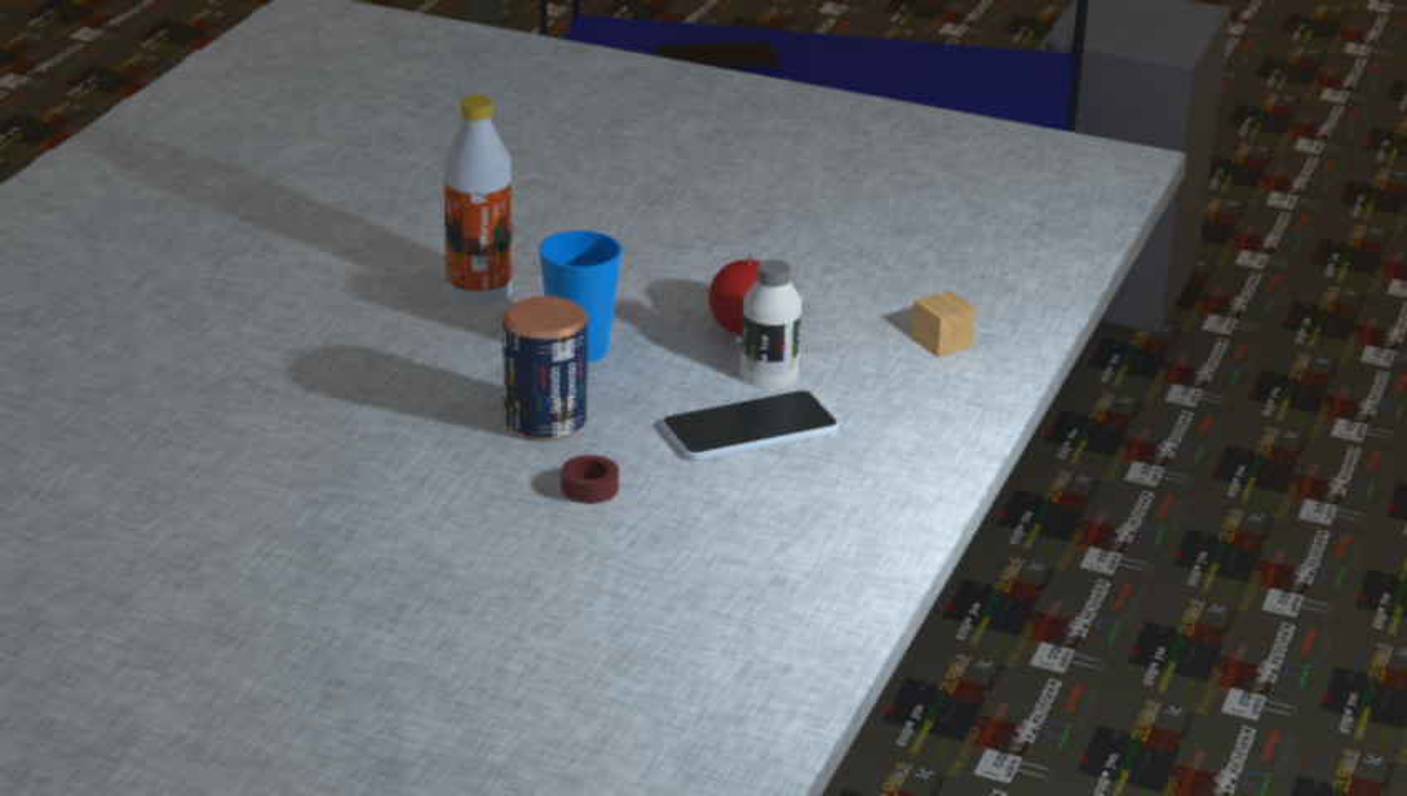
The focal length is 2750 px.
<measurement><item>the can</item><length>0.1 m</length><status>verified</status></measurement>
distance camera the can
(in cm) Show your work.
True span ~ 10.0 cm (your figure)
Endpoints: (545, 297), (545, 440)
Span in pixels = 440 - 297 = 143 px
Depth = focal length * true span / span in pixels = 2750 * 10.0 / 143 = 192.3 cm
